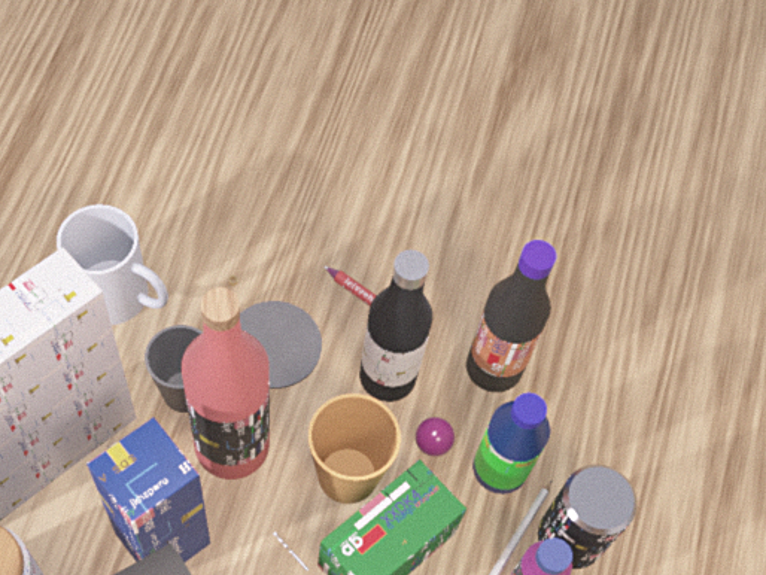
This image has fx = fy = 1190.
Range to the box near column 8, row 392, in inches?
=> Around 38.6 in.
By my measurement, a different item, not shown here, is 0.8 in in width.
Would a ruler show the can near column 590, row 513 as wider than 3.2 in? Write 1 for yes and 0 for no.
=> 0
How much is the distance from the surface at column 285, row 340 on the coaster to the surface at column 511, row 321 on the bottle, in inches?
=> Around 10.2 in.
